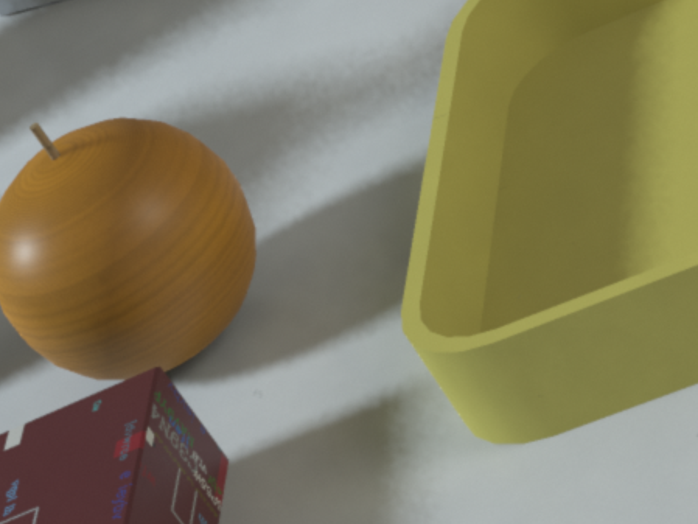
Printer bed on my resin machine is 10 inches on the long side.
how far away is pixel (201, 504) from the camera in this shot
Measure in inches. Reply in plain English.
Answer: Pixel (201, 504) sits 26.2 inches from the camera.
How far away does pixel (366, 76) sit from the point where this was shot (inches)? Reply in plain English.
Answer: The camera sees pixel (366, 76) at a depth of 31.9 inches.
